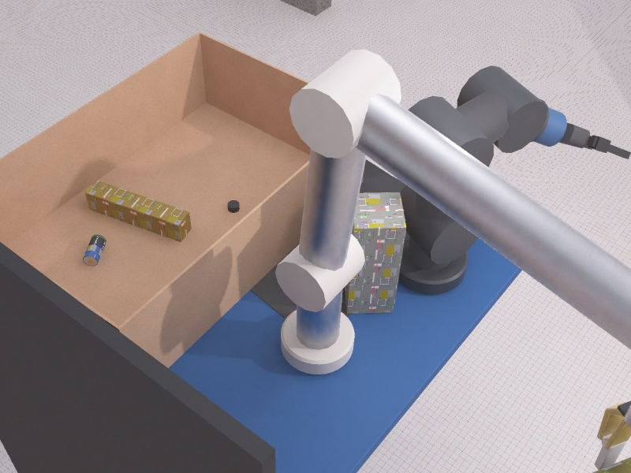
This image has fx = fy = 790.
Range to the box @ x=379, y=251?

~119cm

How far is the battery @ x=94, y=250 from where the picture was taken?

~134cm

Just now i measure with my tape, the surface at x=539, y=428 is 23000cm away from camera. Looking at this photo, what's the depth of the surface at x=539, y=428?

Roughly 202cm. The 23000cm figure must have the wrong number or unit.

